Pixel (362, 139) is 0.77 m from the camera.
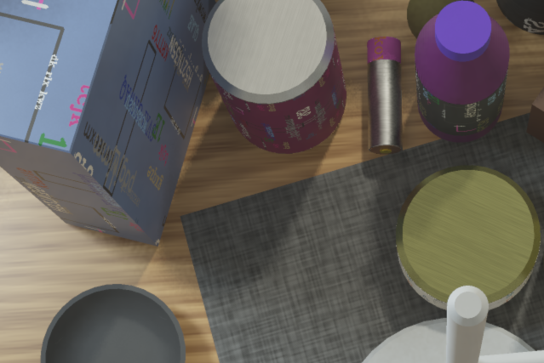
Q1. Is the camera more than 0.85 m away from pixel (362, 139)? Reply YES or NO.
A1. NO

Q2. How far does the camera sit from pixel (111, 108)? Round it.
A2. 0.63 m

